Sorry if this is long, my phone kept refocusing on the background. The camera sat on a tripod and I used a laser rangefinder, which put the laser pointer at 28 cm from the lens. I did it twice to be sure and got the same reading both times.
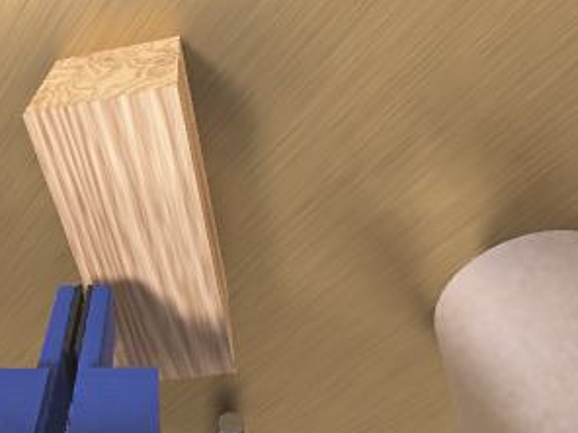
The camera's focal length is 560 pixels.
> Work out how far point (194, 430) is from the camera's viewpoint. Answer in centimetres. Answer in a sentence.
The camera is separated from point (194, 430) by 22.1 cm.
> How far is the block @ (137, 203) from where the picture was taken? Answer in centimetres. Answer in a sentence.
The camera sees the block @ (137, 203) at a depth of 12 cm.
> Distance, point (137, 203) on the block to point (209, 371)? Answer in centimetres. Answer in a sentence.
Going straight from point (137, 203) on the block to point (209, 371) covers 5.6 cm.
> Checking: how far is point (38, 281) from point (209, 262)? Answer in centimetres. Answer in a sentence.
Measured point to point, point (38, 281) and point (209, 262) are 7.5 cm apart.
